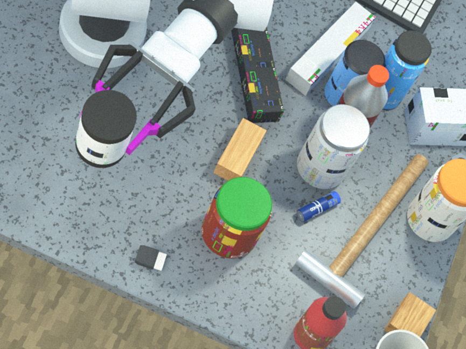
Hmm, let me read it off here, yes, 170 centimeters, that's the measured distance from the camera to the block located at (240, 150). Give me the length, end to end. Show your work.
Distance from the camera = 170.0 cm (as stated)
Opposite edges: (224, 178), (254, 124)
Span in the image = √((254 - 224)² + (178 - 124)²) = 62 px
Focal length ≈ 1170 px
Real span = distance from the camera × span in the image / focal length = 170.0 × 62 / 1170 = 9.0 cm
